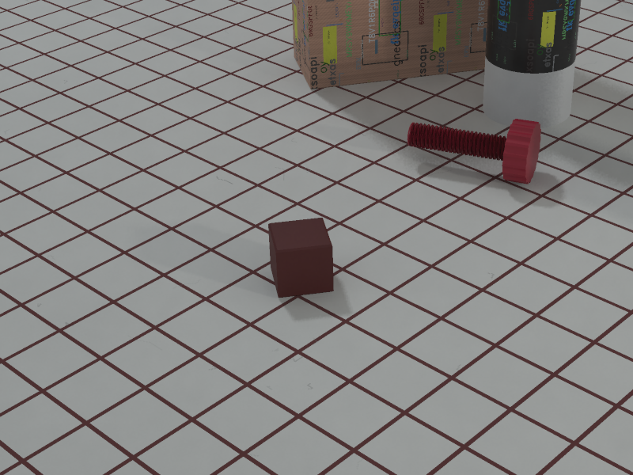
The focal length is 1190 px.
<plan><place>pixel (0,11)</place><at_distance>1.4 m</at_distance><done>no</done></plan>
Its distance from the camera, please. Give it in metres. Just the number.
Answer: 1.015
